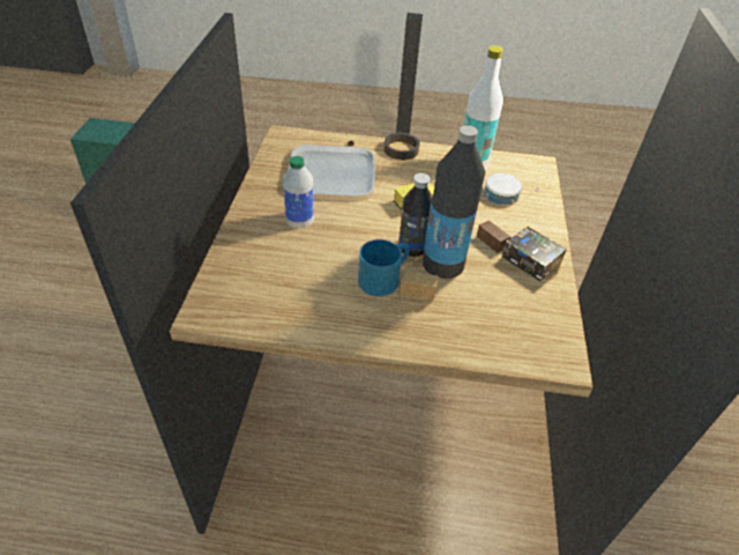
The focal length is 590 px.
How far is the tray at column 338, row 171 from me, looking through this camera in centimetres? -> The range from the camera to the tray at column 338, row 171 is 142.7 cm.
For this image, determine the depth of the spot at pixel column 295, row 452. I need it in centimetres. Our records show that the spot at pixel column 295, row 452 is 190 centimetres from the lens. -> The range from the camera to the spot at pixel column 295, row 452 is 190 cm.
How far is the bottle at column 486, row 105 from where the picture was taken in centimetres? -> The camera depth at the bottle at column 486, row 105 is 131.7 cm.
